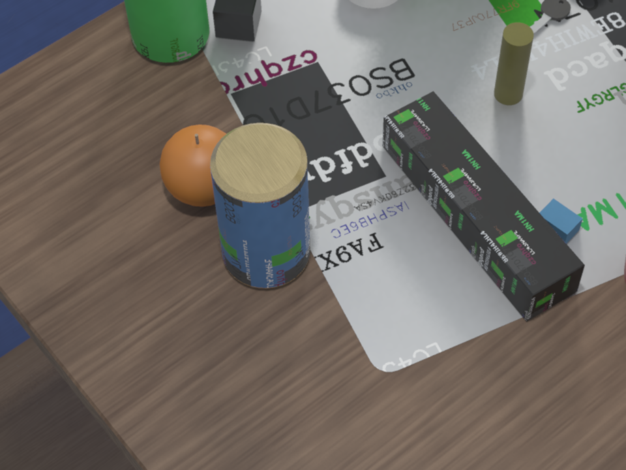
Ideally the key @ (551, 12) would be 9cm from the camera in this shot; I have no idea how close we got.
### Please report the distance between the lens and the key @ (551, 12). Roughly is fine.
Approximately 115cm

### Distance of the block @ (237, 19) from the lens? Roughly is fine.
Approximately 112cm

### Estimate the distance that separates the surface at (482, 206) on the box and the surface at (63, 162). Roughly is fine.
Approximately 33cm

